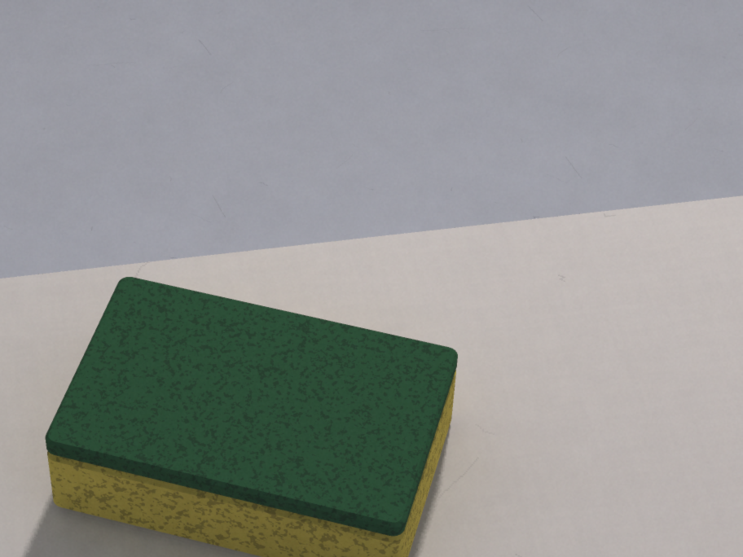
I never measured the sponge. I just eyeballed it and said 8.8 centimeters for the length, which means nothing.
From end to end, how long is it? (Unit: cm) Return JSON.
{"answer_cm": 10.8}
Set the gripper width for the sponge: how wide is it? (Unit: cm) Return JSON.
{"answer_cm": 7.3}
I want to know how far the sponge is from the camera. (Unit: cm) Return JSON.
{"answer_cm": 59.6}
